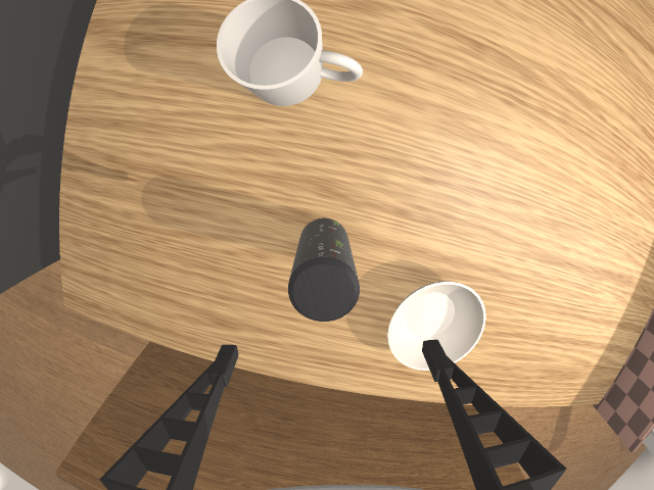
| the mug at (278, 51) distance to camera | 11.8 inches |
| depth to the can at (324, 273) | 9.1 inches |
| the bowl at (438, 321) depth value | 15.5 inches |
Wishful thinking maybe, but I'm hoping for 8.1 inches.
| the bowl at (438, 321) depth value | 15.5 inches |
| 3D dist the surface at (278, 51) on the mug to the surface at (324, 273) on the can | 9.3 inches |
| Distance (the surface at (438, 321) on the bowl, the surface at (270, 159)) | 11 inches |
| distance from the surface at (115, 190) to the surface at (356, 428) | 28.7 inches |
